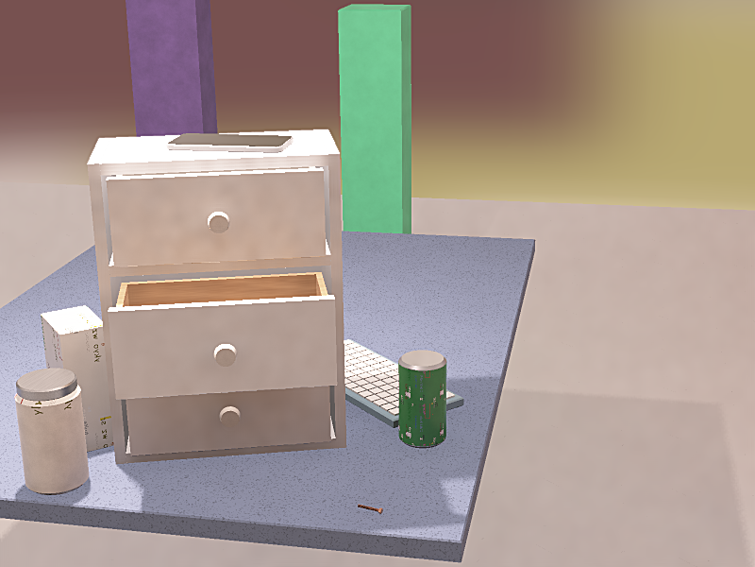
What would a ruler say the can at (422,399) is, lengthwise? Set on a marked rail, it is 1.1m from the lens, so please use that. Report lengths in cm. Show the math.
Depth ≈ 110.0 cm (as stated)
Endpoints: (422, 350), (422, 447)
Span in the image = 447 - 350 = 97 px
Focal length ≈ 1160 px
Actual span = depth × span in the image / focal length = 110.0 × 97 / 1160 = 9.2 cm
